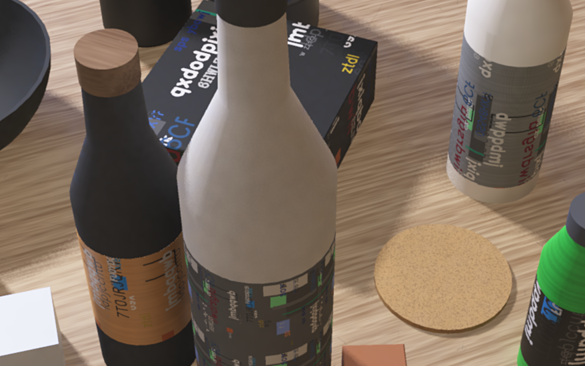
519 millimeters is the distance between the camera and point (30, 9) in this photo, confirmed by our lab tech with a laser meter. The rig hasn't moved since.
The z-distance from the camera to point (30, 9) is 519 millimeters.
